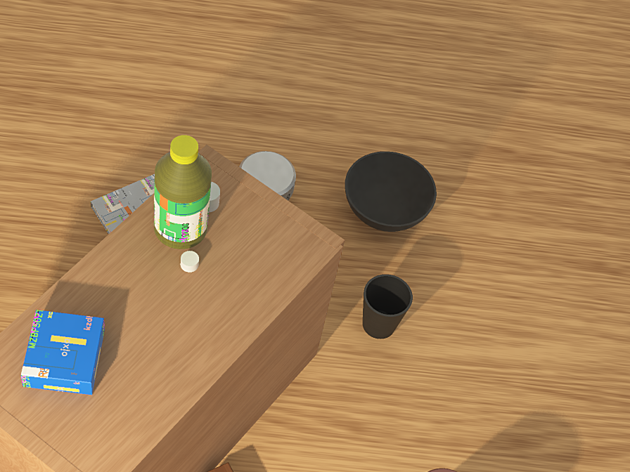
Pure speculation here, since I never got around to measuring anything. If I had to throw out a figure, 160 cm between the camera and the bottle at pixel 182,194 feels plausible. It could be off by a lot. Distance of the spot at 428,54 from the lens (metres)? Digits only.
2.04
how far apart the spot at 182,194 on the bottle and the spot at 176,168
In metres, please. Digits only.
0.03
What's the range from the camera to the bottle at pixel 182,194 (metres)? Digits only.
1.36
